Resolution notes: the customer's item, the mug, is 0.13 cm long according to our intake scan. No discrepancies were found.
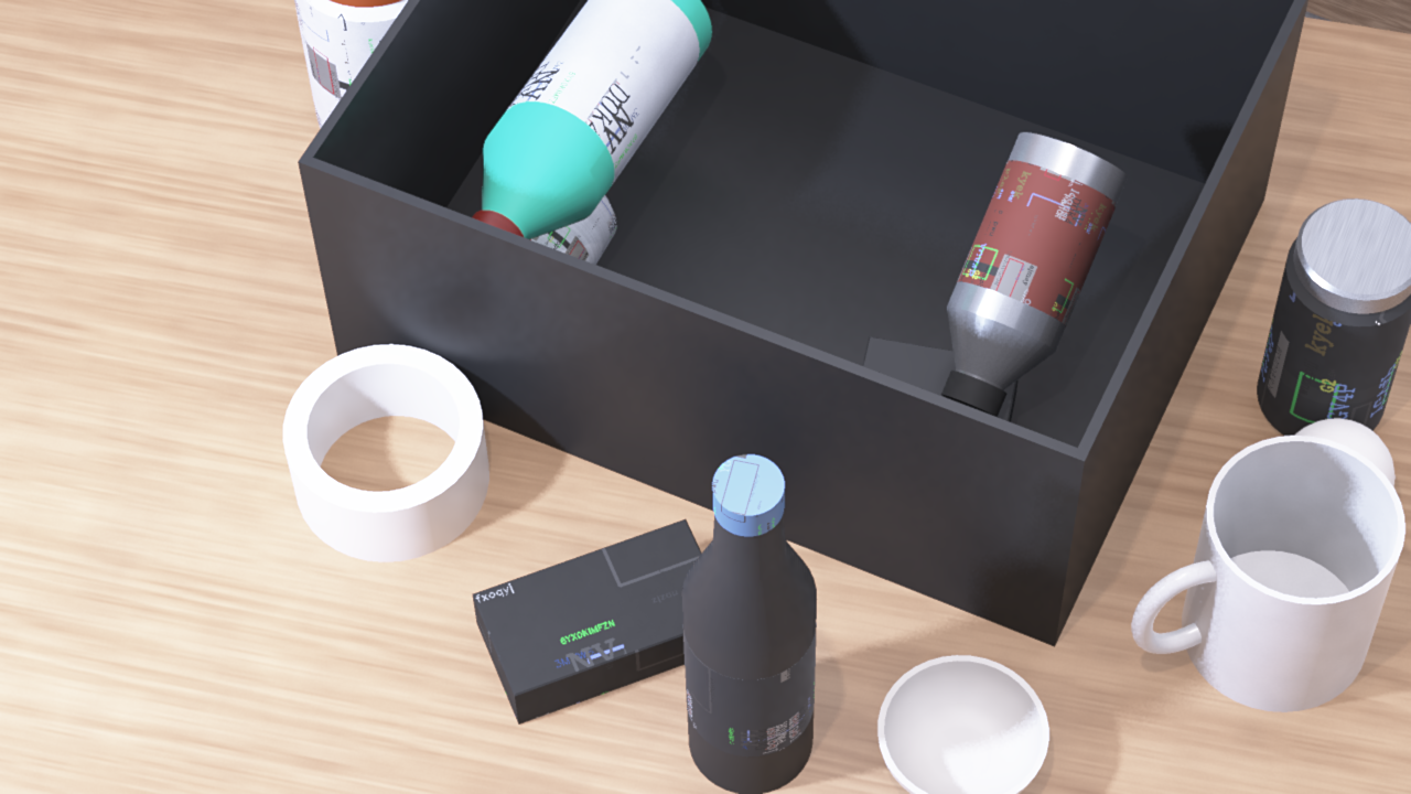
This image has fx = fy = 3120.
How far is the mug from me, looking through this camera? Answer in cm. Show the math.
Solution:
0.13 cm can't be right, so I'll go by the picture.
Actual span ≈ 13.5 cm
Edges: (1219, 690), (1353, 451)
Span in the image = √((1353 − 1219)² + (690 − 451)²) = 274 px
Depth = focal length × actual span ÷ span in the image = 3120 × 13.5 ÷ 274 = 153.7 cm
